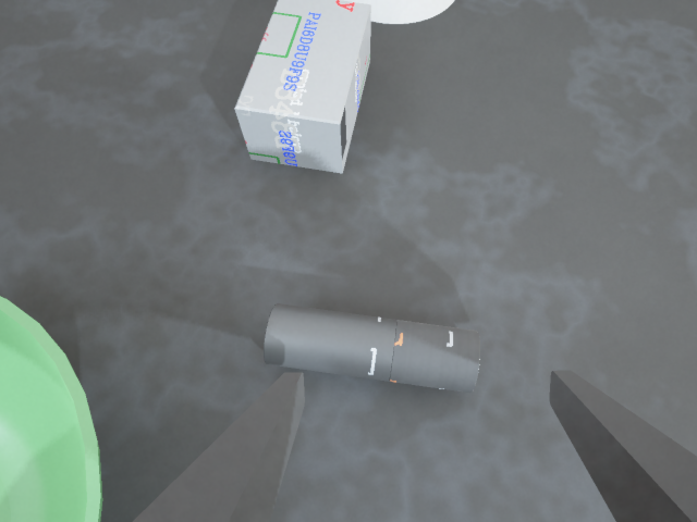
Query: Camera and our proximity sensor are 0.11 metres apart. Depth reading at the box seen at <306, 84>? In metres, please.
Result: 0.19
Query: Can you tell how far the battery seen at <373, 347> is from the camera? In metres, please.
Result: 0.15
